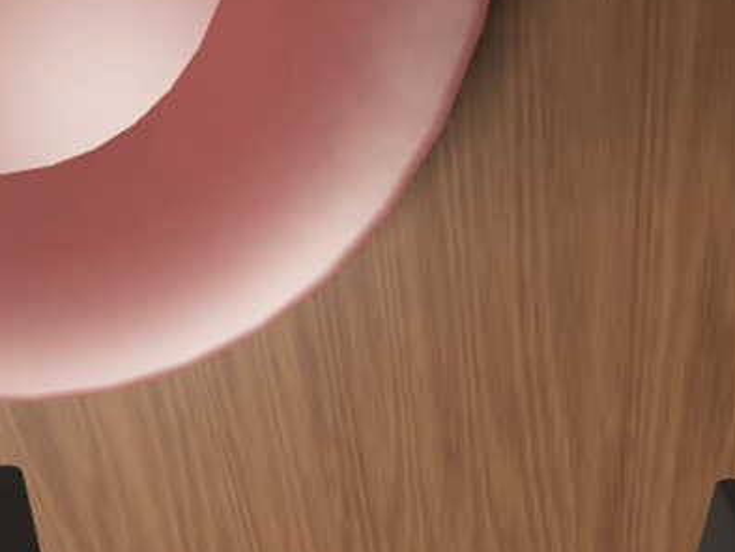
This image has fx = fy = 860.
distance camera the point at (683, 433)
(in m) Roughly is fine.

Its depth is about 0.2 m.

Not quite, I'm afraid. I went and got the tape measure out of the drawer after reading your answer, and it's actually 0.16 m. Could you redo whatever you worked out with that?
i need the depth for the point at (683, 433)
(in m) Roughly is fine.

According to the information above, 0.16 m.

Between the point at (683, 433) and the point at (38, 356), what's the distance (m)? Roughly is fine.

Straight line: 0.12 m.

